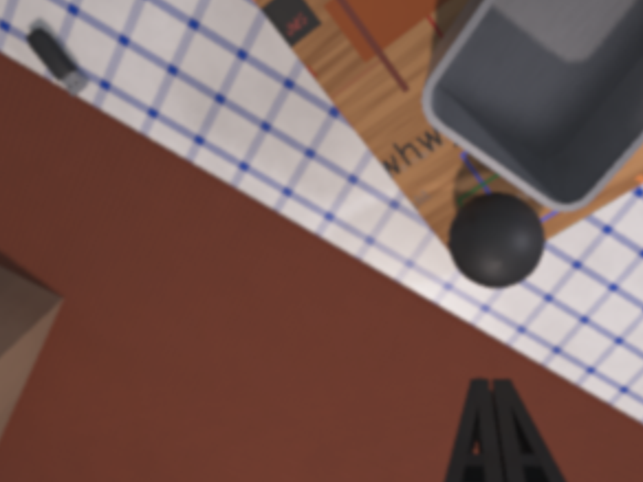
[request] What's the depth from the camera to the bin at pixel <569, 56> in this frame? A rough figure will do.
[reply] That's 40 centimeters.
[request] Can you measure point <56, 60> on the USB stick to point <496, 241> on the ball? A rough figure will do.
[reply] roughly 31 centimeters
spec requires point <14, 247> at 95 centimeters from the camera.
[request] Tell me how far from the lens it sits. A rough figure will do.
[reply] Estimated at 155 centimeters.
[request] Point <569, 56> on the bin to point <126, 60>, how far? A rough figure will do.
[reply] It comes to 29 centimeters.
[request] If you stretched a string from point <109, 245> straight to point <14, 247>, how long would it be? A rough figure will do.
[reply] Looks like 21 centimeters.
